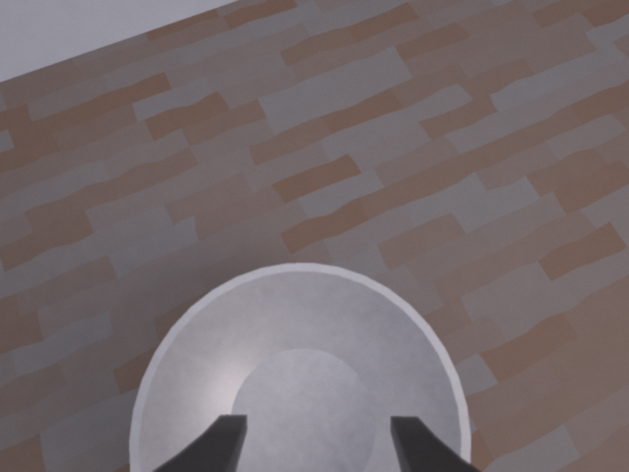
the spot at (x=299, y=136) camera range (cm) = 22.8
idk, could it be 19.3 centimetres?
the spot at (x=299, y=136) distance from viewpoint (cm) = 22.8
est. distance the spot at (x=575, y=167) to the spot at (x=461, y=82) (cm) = 7
